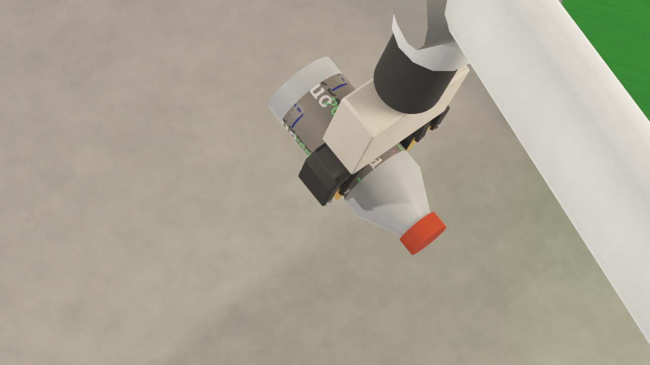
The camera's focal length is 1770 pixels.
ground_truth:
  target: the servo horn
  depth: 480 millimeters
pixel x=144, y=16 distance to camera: 2840 millimeters.
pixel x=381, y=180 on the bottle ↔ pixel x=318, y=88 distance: 76 millimeters.
